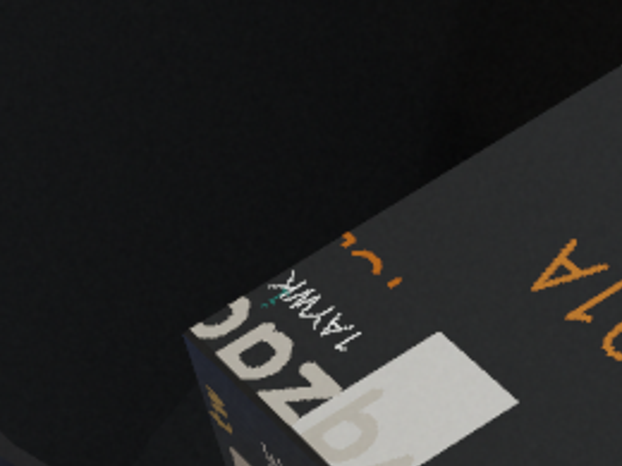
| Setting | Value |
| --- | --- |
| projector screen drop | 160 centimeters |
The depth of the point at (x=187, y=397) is 73 centimeters.
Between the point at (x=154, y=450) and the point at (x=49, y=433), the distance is 4 centimeters.
